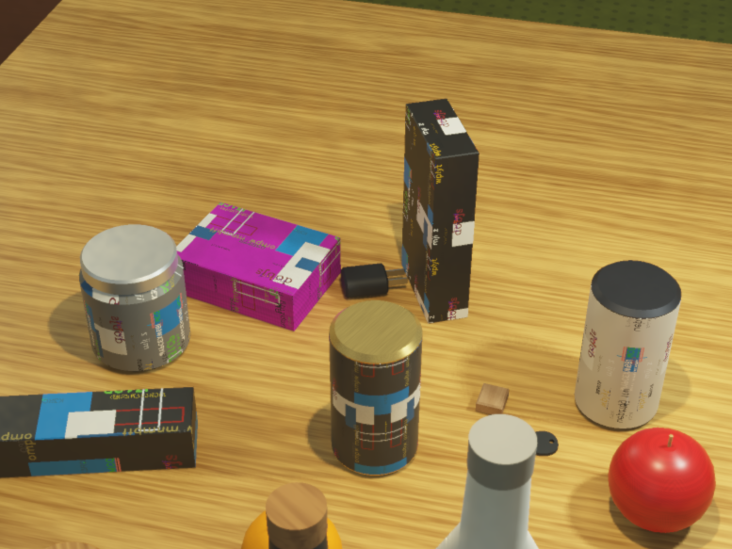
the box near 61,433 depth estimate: 35.5 in
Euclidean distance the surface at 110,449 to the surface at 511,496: 17.5 in
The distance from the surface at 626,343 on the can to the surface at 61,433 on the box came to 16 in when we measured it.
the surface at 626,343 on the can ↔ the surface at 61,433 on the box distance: 16 in
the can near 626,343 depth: 34.5 in
